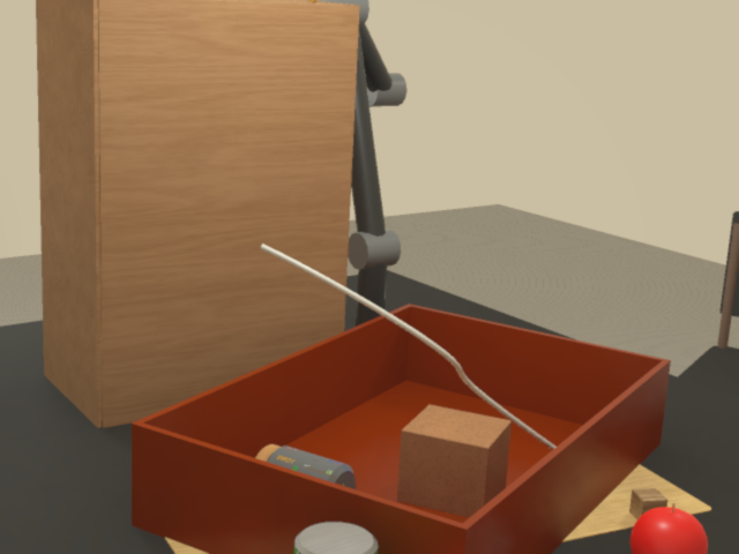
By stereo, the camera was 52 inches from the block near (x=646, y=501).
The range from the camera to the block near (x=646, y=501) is 52 inches.
